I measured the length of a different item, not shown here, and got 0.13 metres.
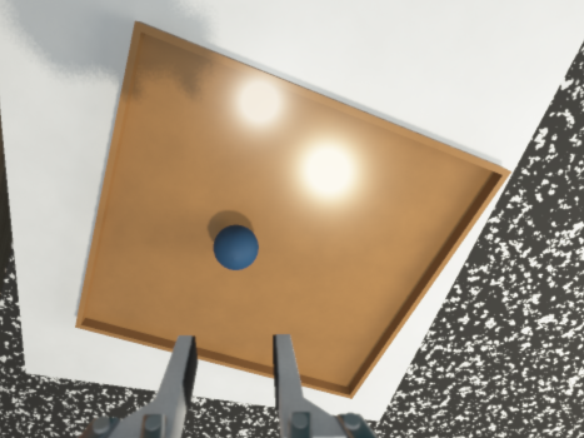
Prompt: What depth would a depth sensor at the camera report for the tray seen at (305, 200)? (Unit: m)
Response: 0.336

